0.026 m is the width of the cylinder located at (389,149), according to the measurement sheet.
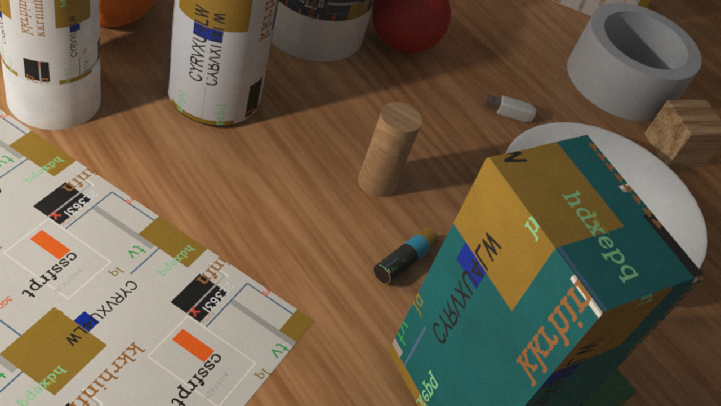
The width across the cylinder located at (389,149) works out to 0.026 m.
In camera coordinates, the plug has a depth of 0.629 m.
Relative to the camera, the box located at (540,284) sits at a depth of 0.334 m.
